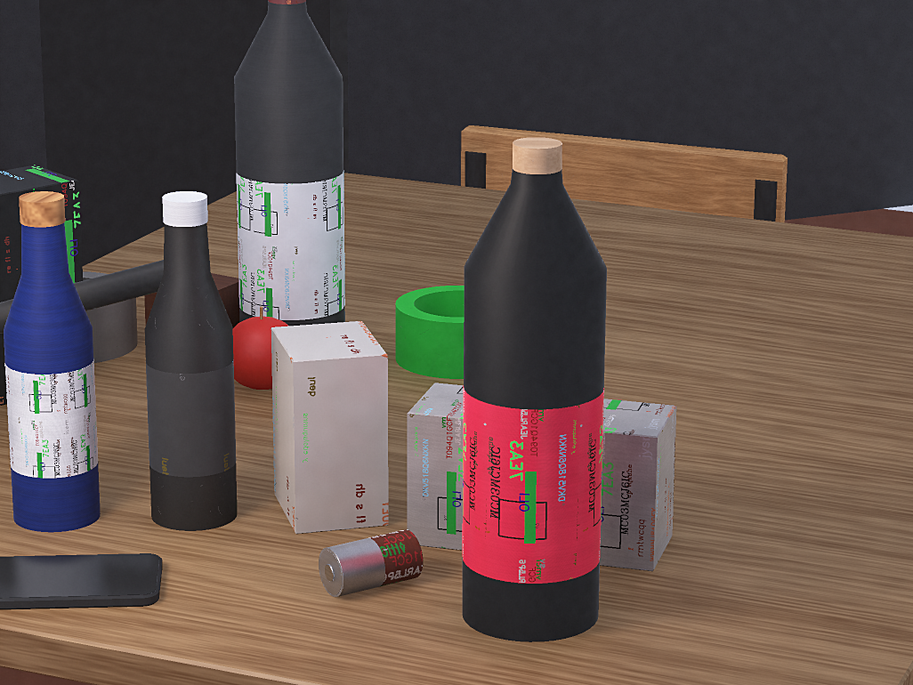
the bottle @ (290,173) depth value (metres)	2.1
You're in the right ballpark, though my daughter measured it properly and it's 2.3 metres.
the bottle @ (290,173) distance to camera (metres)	2.3
